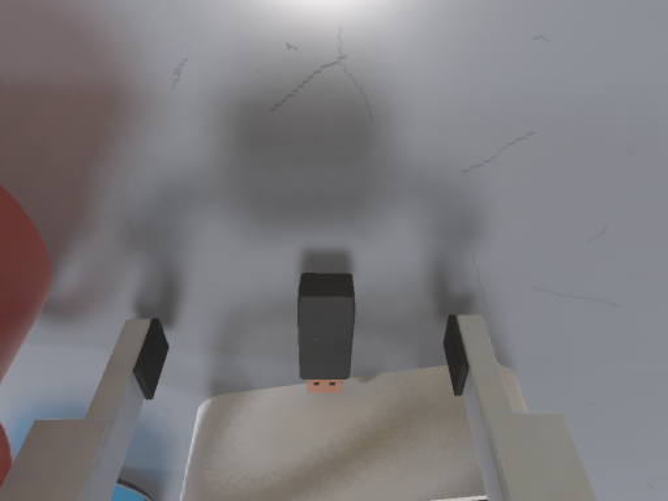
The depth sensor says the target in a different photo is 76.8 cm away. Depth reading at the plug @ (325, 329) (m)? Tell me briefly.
Roughly 0.138 m from the viewpoint.

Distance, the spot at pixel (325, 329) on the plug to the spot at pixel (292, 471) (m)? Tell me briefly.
Around 0.05 m.

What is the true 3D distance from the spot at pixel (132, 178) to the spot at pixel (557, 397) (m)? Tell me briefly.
0.166 m

